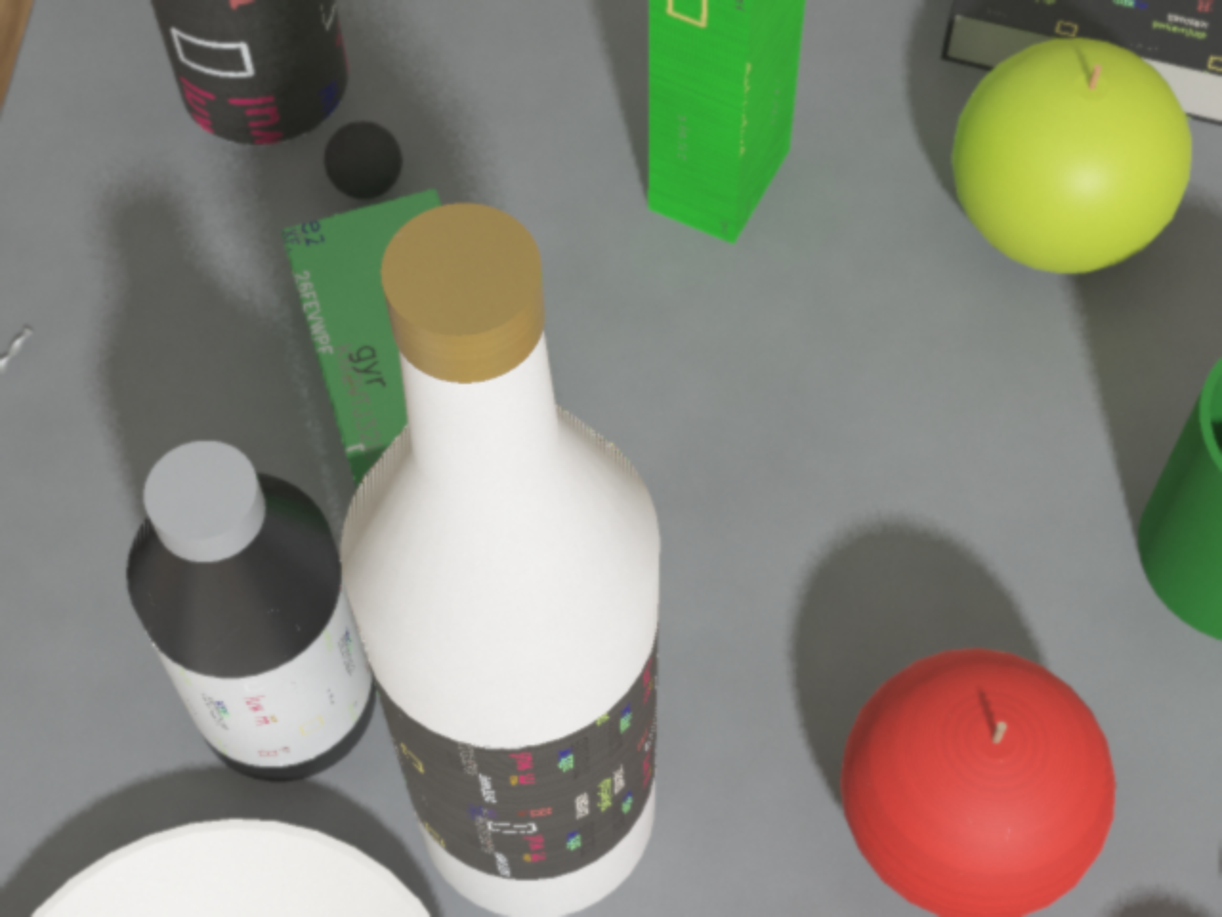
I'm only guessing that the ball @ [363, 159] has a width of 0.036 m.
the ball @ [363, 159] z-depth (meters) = 0.725
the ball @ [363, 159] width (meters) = 0.028
